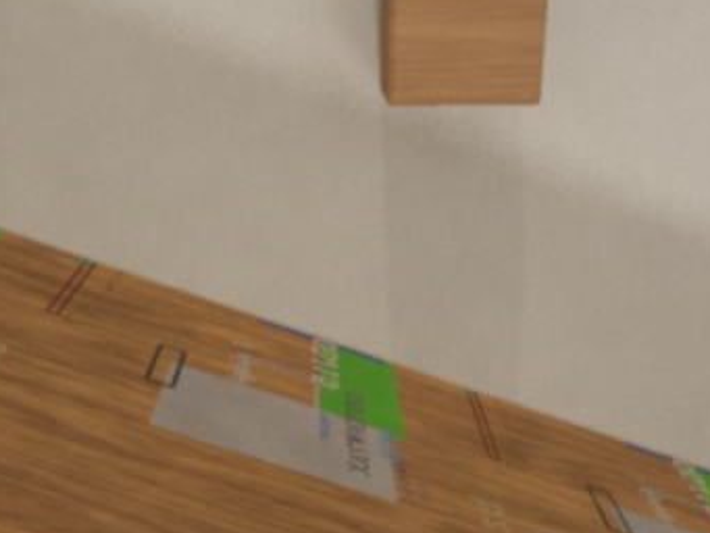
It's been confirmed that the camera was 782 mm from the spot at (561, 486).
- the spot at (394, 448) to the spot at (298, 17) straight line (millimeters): 476
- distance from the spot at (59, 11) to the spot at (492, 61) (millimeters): 161
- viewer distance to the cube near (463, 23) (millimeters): 279
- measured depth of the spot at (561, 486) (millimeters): 782
